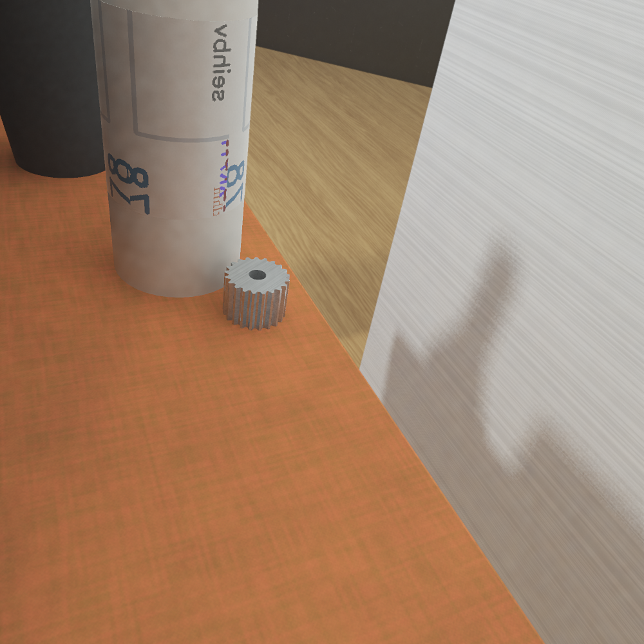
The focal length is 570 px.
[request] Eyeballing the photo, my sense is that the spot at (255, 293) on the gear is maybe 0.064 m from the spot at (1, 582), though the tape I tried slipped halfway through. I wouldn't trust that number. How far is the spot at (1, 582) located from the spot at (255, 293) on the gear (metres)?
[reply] roughly 0.131 m
